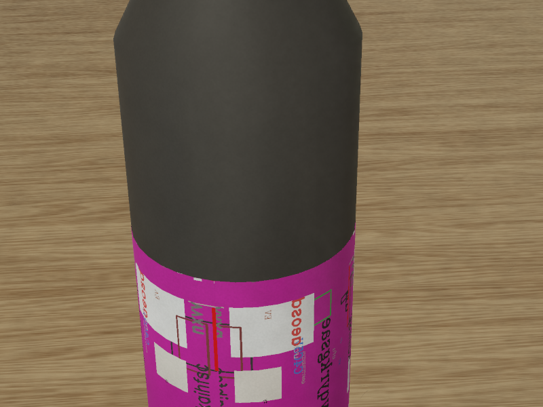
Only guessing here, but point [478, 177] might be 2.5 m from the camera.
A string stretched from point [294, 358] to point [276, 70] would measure 0.119 m.
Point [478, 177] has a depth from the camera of 2.482 m.
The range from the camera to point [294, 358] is 0.384 m.
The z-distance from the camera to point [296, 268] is 0.363 m.
